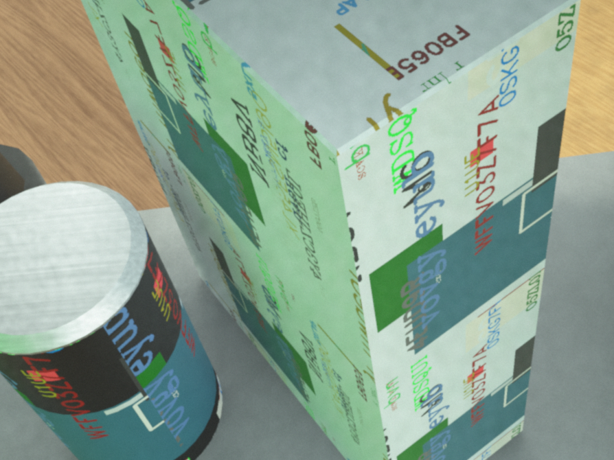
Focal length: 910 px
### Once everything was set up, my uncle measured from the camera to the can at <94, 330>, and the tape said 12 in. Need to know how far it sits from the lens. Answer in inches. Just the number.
12

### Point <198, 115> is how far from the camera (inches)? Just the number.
10.6

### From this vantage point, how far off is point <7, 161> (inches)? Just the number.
31.7

